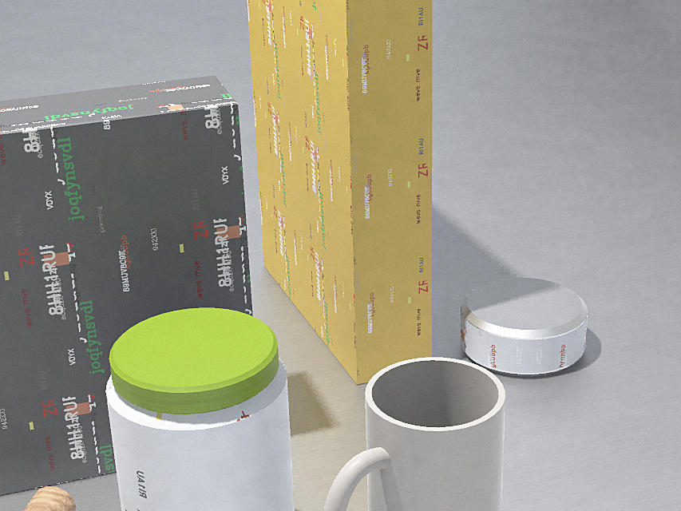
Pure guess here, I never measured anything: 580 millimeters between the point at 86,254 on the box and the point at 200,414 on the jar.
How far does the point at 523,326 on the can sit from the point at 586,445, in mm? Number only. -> 96
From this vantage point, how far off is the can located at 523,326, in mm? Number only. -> 786
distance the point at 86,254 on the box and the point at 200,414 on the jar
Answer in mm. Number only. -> 140
